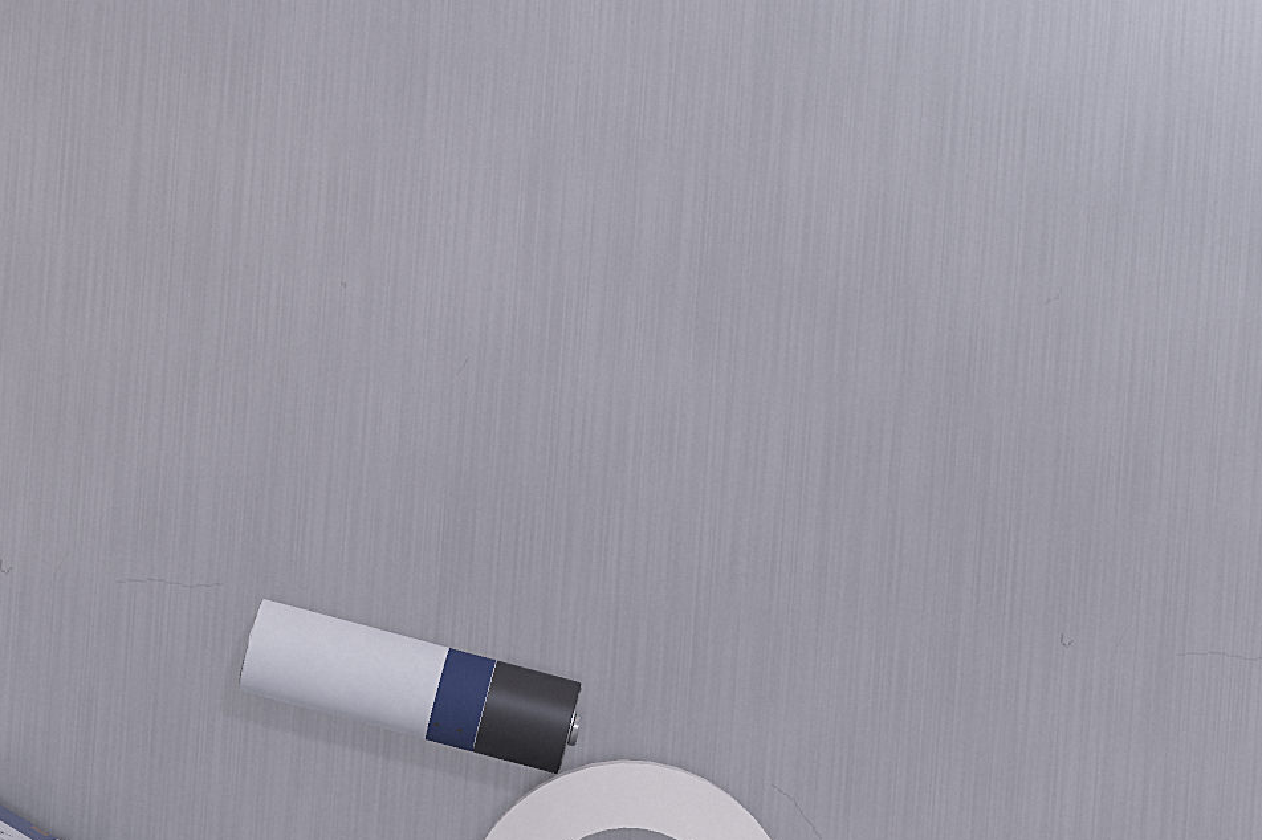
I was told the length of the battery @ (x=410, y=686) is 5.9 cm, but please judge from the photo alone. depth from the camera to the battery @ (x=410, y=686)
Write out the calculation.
Physical size ≈ 5.1 cm
Edge pixels: (248, 643), (578, 730)
Apparent size = √((578 - 248)² + (730 - 643)²) = 341 px
Focal length ≈ 5070 px
Distance from the camera = focal length × physical size / apparent size = 5070 × 5.1 / 341 = 75.8 cm
